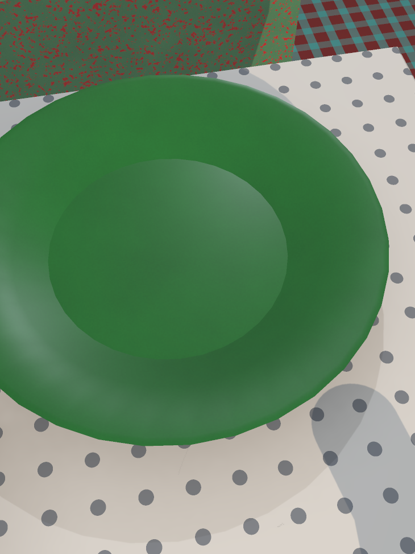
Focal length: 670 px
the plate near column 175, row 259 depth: 29 centimeters
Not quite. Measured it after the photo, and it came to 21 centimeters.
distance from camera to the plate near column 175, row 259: 21 centimeters
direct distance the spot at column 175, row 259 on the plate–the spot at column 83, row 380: 5 centimeters
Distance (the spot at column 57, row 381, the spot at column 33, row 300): 3 centimeters
